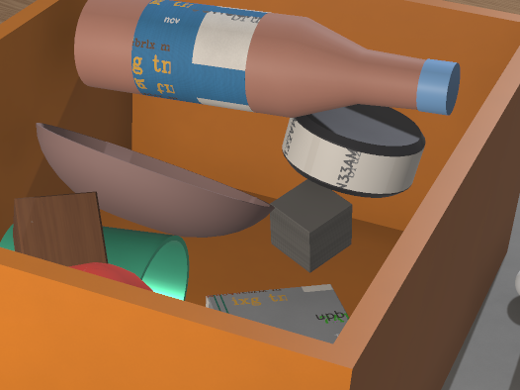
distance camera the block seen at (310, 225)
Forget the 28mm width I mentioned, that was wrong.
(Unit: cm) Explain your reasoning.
Physical span ≈ 5.3 cm
Endpoints: (276, 247), (345, 200)
Span in the image = √((345 − 276)² + (247 − 200)²) = 83 px
Focal length ≈ 1280 px
Depth = focal length × physical span / span in the image = 1280 × 5.3 / 83 = 81.7 cm
